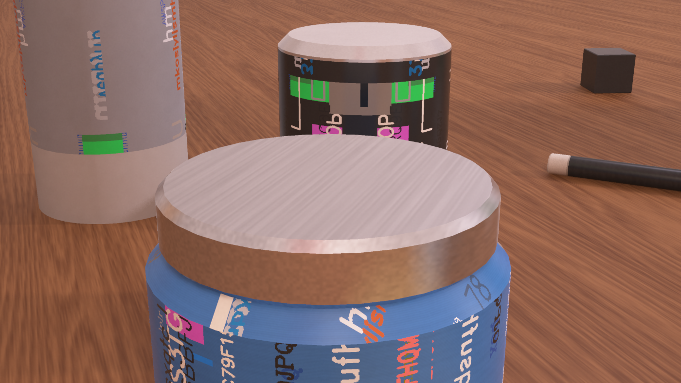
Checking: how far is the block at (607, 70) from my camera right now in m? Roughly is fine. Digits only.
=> 0.76
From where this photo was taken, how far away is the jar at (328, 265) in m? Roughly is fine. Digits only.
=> 0.16
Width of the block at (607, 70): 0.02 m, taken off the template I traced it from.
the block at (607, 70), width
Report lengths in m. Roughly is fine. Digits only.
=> 0.02
